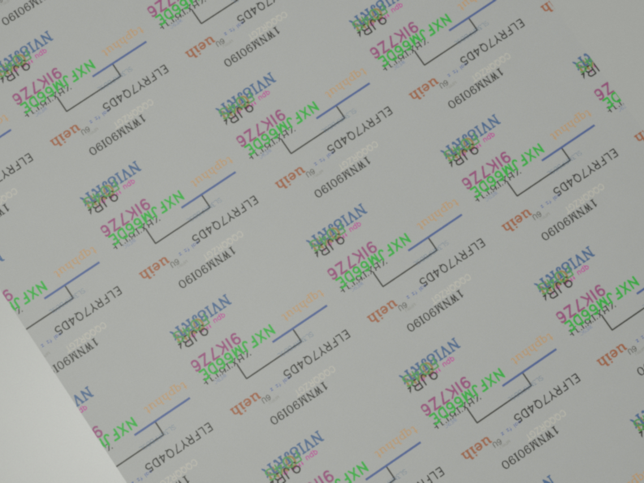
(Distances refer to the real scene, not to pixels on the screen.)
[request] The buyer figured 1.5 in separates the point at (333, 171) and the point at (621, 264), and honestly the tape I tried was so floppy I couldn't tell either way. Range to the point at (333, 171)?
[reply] About 24.5 in
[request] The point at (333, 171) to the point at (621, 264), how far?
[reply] About 4 in
